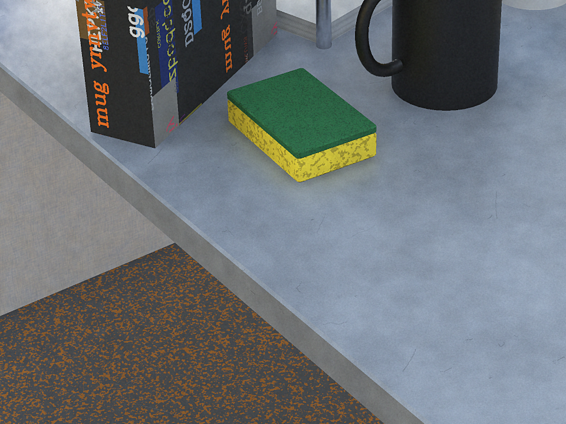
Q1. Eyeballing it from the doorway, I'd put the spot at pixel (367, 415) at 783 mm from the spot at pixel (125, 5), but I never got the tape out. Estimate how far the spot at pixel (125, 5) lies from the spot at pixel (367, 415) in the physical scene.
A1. ~1009 mm

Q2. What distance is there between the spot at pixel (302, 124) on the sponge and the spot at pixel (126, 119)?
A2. ~129 mm

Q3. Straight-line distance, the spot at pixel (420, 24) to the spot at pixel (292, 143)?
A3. ~137 mm

